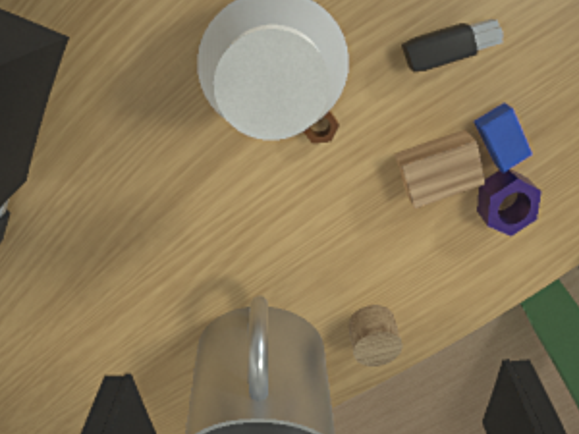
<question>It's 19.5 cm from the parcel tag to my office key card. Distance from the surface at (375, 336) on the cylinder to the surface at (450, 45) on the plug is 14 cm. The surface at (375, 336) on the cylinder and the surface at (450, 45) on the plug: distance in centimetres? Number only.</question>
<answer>14</answer>
